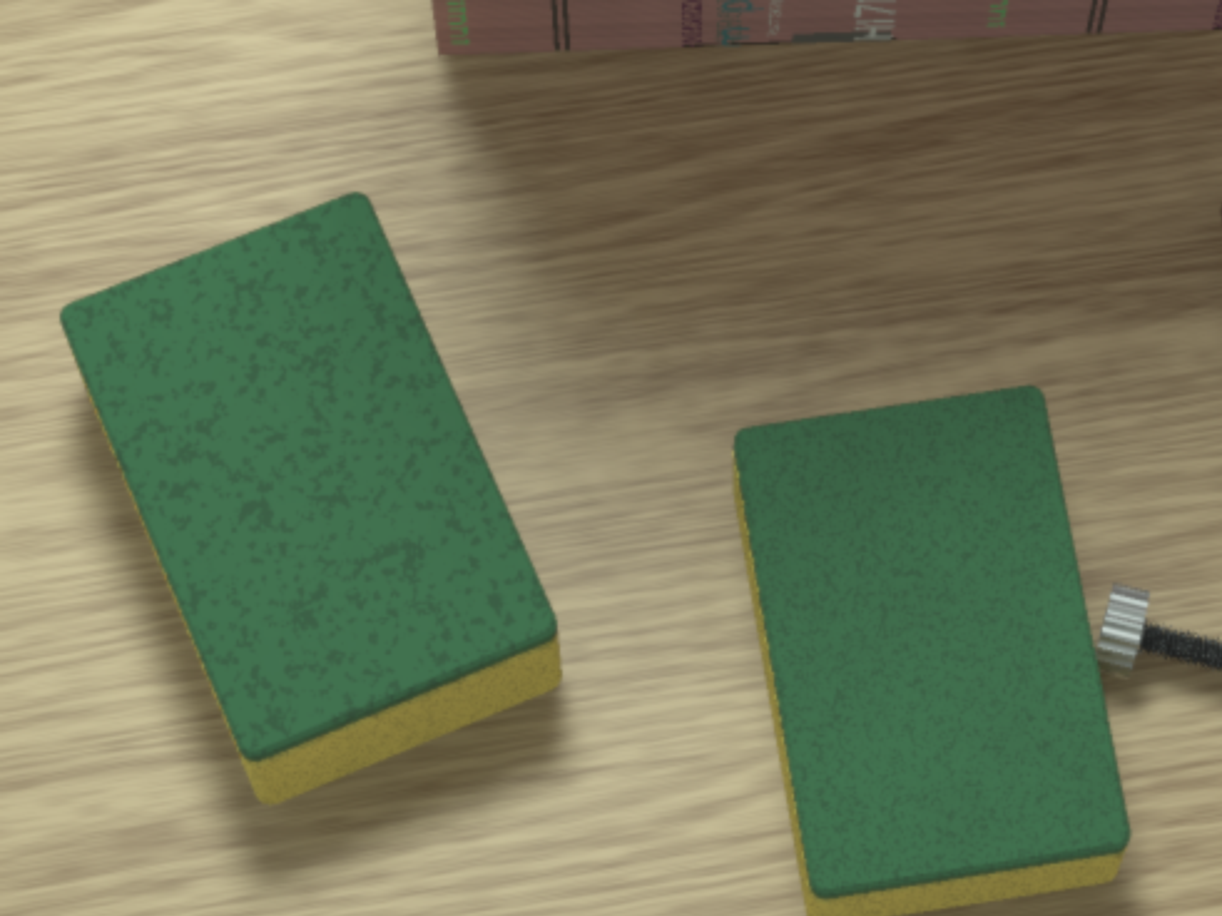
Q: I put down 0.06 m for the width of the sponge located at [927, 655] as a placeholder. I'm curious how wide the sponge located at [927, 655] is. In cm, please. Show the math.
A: Depth ≈ 86.7 cm
Endpoints: (768, 682), (1089, 626)
Span in pixels = √((1089 - 768)² + (682 - 626)²) = 326 px
Focal length ≈ 4230 px
Physical span = depth × span in pixels / focal length = 86.7 × 326 / 4230 = 6.7 cm
